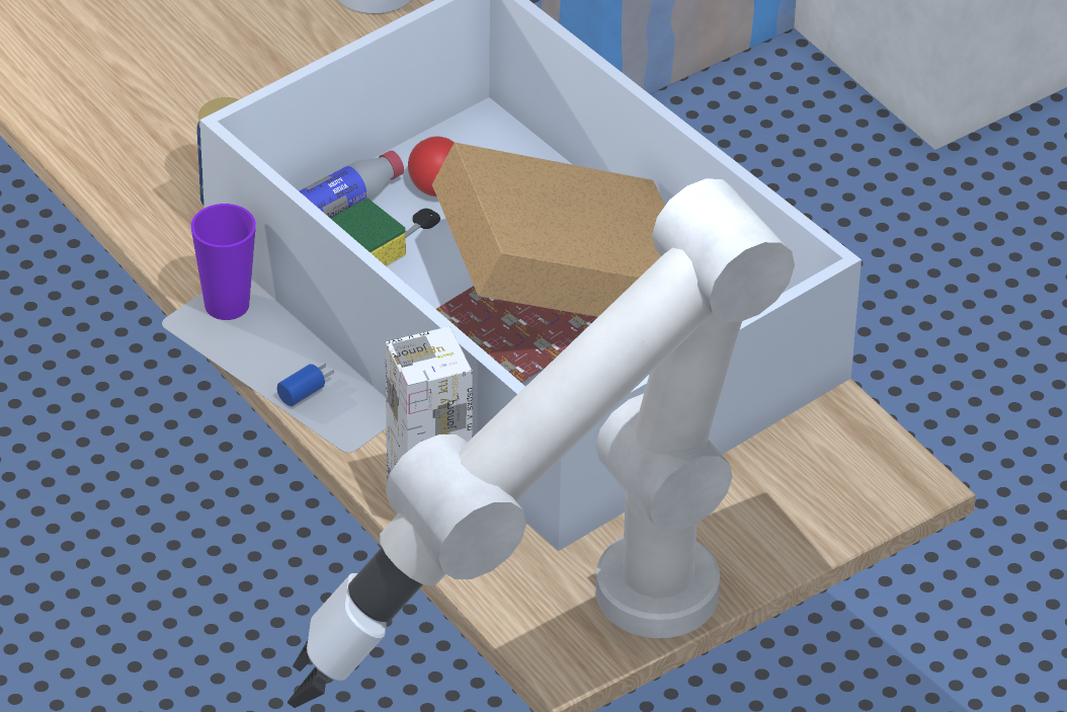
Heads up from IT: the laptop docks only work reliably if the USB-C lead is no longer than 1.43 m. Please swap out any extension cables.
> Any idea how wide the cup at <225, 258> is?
Roughly 0.06 m.
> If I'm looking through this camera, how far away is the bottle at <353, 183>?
4.81 m, roughly.
